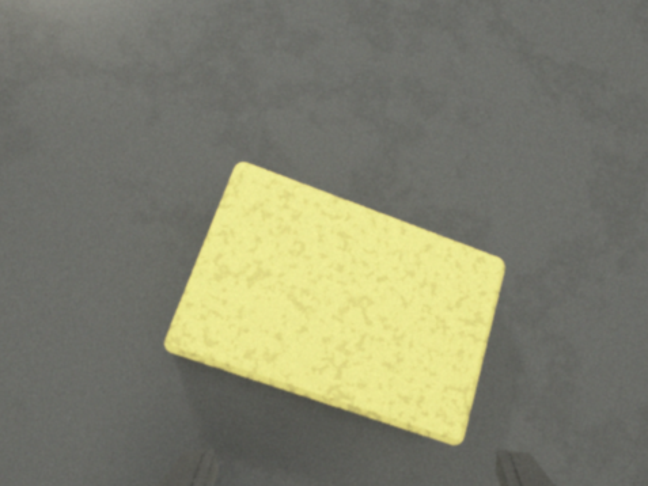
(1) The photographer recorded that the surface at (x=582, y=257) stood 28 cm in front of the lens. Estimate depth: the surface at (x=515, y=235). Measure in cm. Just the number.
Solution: 27.6
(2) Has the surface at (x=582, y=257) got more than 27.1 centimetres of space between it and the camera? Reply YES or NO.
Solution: YES
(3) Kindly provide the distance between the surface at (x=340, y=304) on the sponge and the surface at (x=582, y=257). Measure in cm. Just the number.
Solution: 12.8
